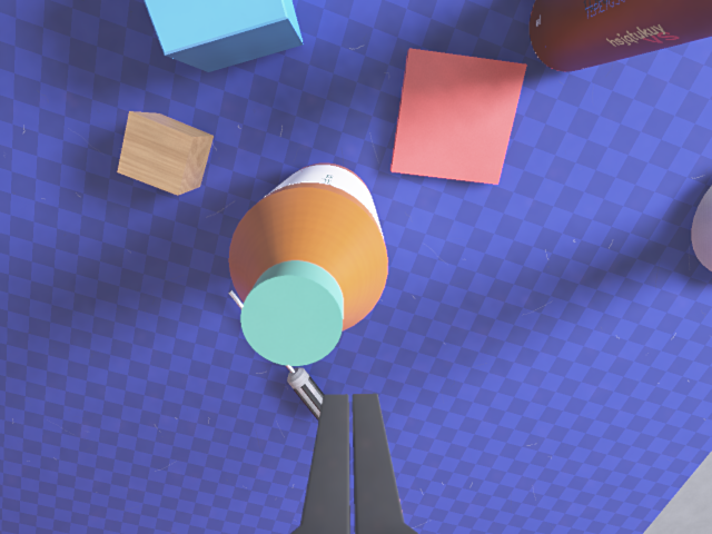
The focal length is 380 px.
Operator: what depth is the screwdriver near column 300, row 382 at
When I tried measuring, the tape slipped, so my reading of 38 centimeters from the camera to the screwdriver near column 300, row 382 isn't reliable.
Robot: 28.9 centimeters
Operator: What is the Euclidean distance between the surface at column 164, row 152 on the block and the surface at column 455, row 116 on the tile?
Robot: 17.1 centimeters
